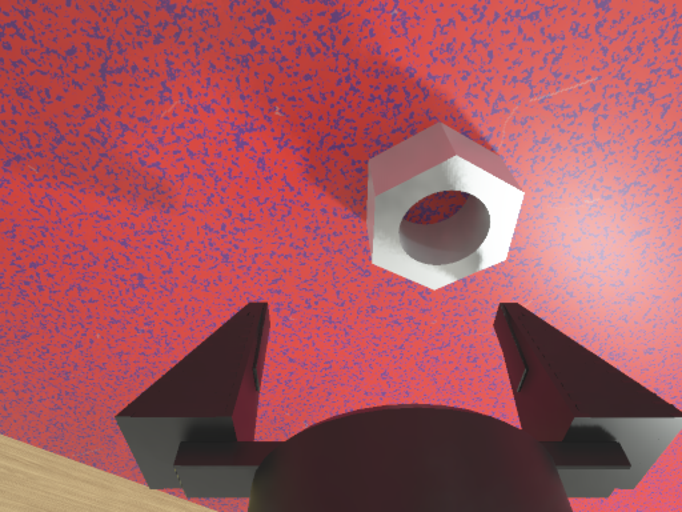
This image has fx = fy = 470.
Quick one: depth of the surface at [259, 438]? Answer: 22.7 centimetres
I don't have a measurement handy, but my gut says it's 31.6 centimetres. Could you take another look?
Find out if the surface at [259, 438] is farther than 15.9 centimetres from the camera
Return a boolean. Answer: true
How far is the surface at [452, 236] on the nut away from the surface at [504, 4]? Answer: 6.3 centimetres
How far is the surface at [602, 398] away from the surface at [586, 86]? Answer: 8 centimetres
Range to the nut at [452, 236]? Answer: 14.3 centimetres
